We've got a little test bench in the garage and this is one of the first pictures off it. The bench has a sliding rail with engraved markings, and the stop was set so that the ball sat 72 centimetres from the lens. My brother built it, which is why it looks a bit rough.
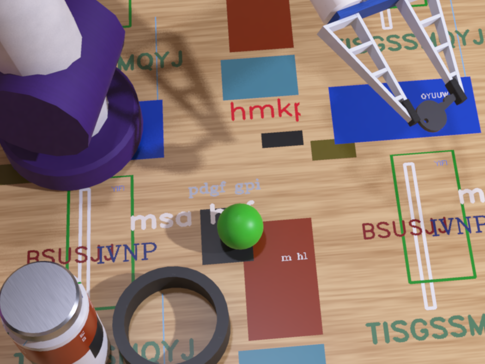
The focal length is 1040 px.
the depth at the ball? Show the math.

Distance = 72.0 cm (your figure)
Answer: 72.0 cm
